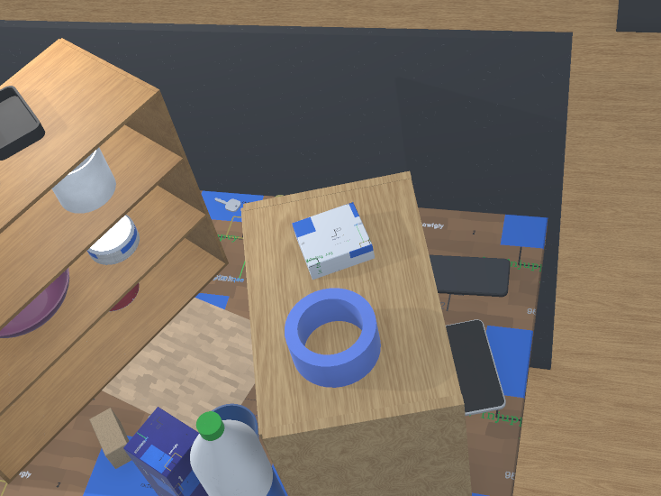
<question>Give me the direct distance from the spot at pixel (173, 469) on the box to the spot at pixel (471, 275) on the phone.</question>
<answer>Roughly 596mm</answer>
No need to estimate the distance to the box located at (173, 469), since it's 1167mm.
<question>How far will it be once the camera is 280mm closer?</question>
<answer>887mm</answer>
